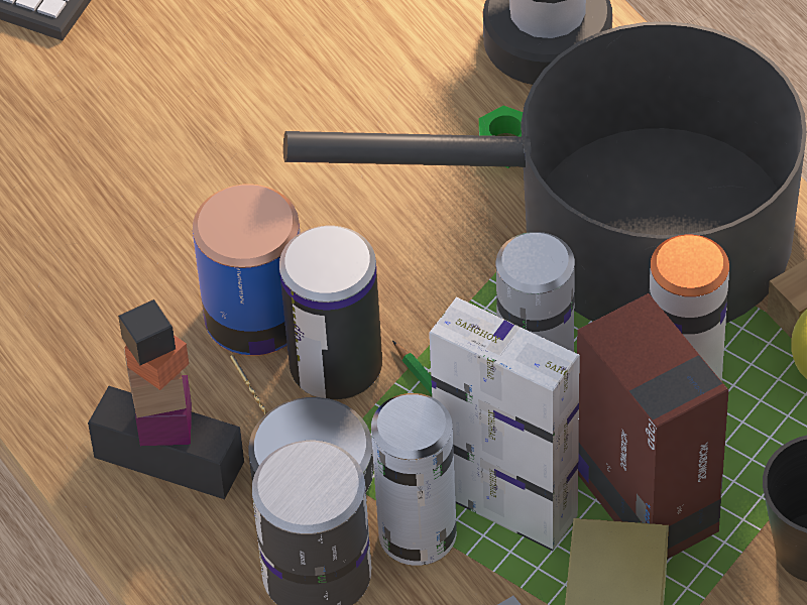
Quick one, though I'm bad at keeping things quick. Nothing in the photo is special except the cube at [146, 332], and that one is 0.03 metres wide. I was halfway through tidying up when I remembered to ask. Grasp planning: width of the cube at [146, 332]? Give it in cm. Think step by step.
Actual span = 3.0 cm (from the question)
No estimate is needed, so the answer is 3.0 cm.
